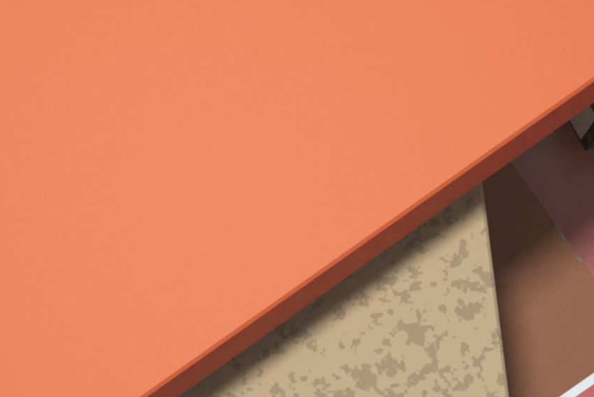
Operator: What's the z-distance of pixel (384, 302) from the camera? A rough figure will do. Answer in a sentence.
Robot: The range from the camera to pixel (384, 302) is 27 cm.
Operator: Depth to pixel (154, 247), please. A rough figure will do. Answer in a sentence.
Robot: Measured from the camera, pixel (154, 247) is 25 cm away.
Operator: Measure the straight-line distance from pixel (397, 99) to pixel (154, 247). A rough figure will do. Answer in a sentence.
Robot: The vector from pixel (397, 99) to pixel (154, 247) has a length of 6 cm.
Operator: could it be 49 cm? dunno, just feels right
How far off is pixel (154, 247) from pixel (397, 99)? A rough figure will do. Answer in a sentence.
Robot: A string stretched from pixel (397, 99) to pixel (154, 247) would measure 6 cm.
